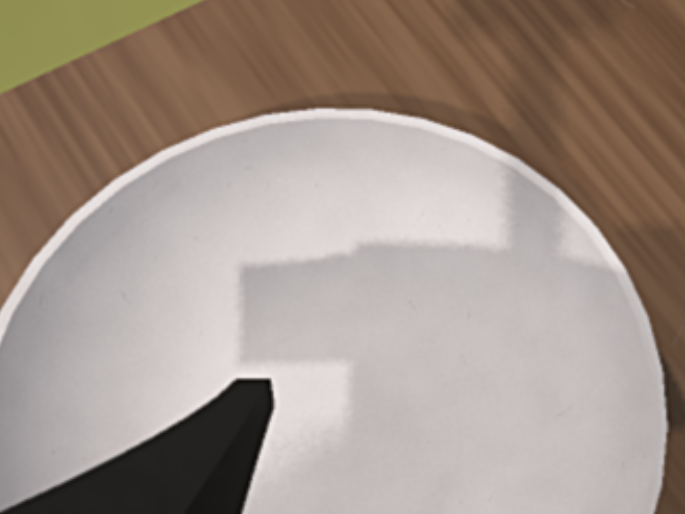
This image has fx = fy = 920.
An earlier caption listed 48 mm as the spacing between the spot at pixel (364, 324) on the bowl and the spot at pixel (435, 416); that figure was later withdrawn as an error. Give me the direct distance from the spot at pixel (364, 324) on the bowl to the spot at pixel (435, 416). 35 mm
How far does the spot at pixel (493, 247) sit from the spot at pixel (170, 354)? 97 mm
